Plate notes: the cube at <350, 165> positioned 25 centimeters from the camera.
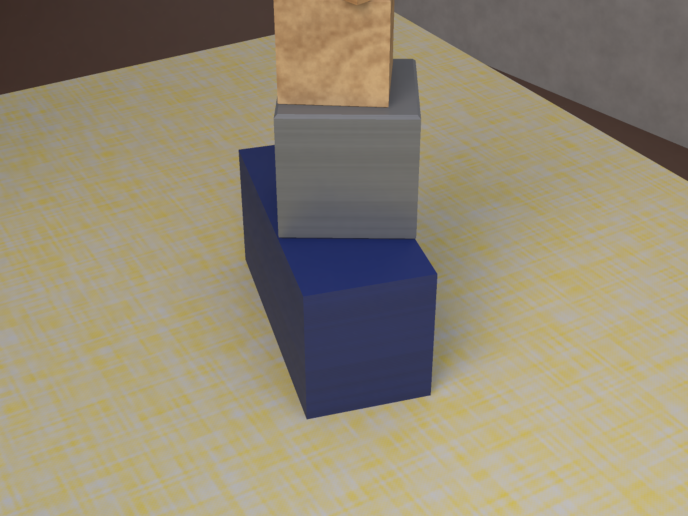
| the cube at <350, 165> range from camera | 25 centimeters |
